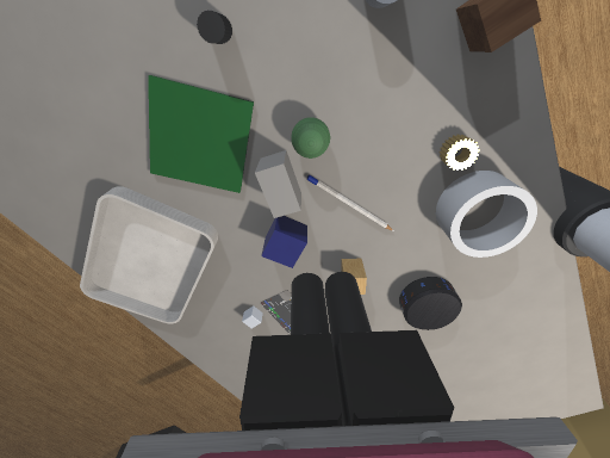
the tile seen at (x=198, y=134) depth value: 34 cm
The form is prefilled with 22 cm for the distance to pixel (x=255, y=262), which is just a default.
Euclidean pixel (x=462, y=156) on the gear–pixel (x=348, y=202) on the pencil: 14 cm
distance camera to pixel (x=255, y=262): 44 cm
